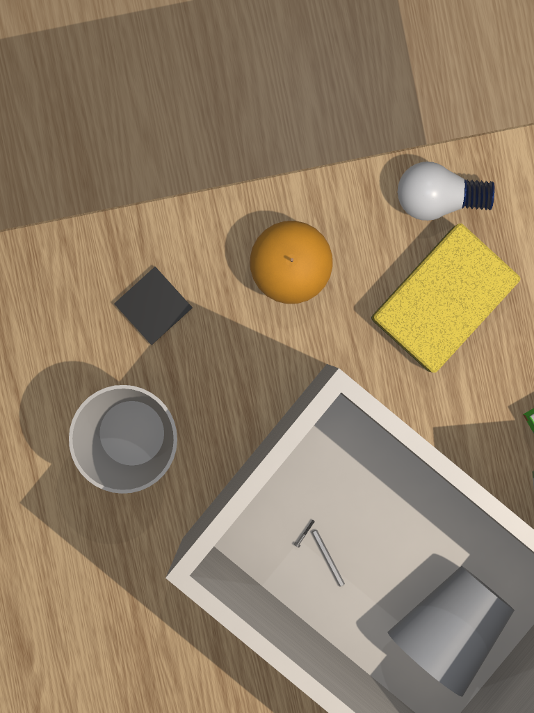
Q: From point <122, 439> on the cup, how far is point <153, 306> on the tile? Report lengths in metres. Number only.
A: 0.12
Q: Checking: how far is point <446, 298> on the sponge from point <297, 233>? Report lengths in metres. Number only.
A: 0.14
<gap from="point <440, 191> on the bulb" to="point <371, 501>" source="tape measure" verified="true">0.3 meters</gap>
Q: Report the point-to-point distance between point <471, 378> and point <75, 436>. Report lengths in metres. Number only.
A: 0.38
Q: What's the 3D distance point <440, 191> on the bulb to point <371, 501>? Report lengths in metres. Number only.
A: 0.3
